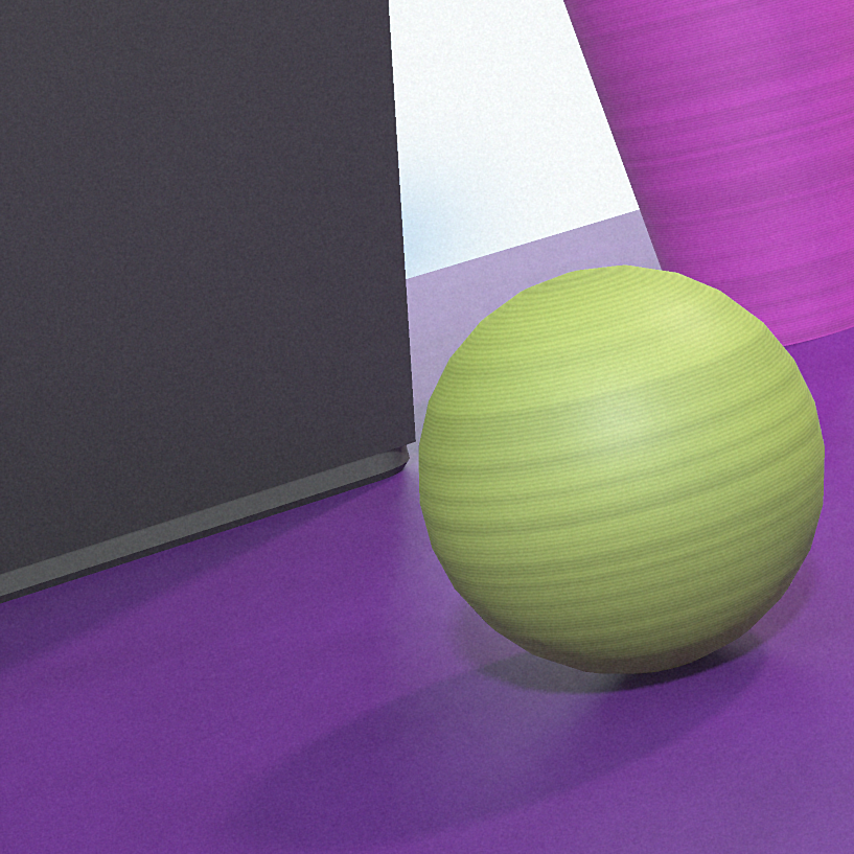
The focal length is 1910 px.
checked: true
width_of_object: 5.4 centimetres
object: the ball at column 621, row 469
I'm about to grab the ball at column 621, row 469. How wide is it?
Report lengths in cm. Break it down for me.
True size = 5.4 cm (from the question)
No estimate is needed, so the answer is 5.4 cm.
